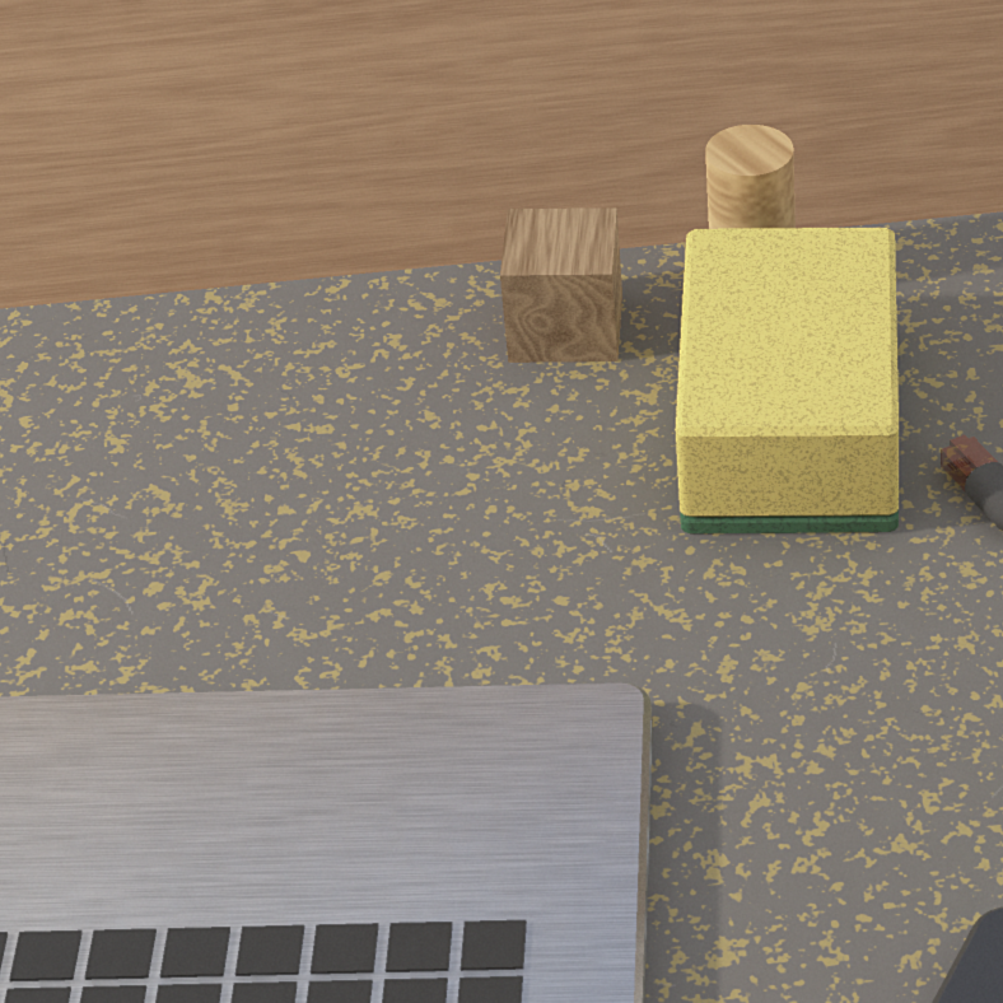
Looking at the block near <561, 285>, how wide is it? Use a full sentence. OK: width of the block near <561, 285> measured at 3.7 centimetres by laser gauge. The span of the block near <561, 285> from edge to edge is 3.7 centimetres.
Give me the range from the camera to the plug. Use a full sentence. The plug is at a depth of 101.4 centimetres.
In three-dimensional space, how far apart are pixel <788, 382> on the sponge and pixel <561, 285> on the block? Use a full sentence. Taking depth into account, pixel <788, 382> on the sponge and pixel <561, 285> on the block are 9.4 centimetres apart.
